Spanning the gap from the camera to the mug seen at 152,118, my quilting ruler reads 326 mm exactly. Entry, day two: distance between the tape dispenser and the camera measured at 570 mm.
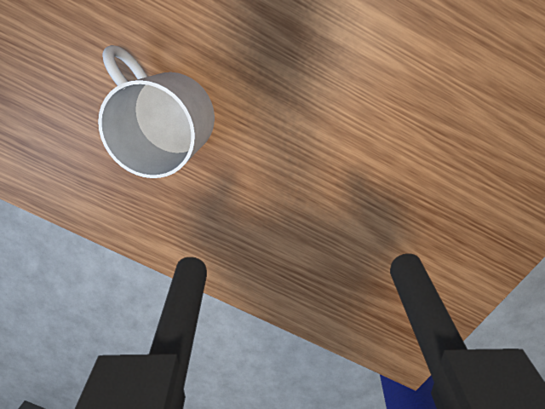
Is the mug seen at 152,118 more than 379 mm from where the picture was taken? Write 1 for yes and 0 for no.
0

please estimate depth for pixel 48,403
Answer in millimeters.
1275 mm.

